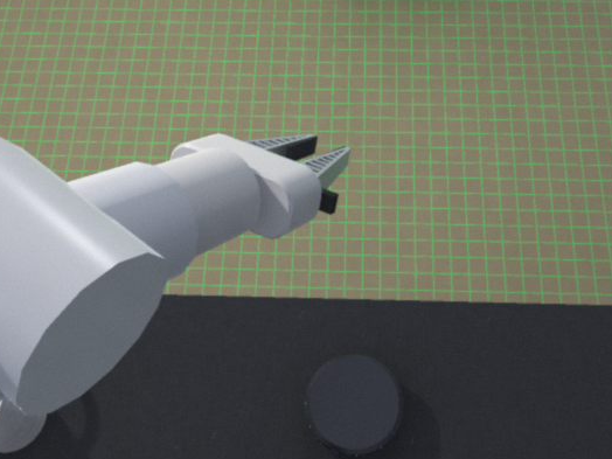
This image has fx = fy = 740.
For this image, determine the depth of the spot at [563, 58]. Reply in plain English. Around 177 cm.
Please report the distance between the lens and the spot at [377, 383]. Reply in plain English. 64 cm or so.
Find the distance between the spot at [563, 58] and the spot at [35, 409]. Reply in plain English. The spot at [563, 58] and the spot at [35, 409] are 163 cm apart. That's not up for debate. It's 163 cm.
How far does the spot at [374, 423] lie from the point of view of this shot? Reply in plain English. The depth is 59 cm.
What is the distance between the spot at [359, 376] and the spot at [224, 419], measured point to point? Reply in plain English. I get 12 cm.
